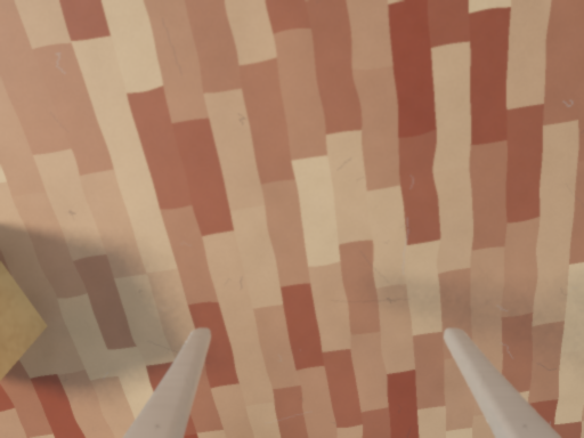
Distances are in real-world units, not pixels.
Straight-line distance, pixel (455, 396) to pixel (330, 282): 0.081 m.
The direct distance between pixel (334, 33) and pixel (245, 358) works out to 0.129 m.
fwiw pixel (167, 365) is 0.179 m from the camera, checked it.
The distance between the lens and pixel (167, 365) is 0.179 m.
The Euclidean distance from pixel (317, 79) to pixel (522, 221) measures 0.093 m.
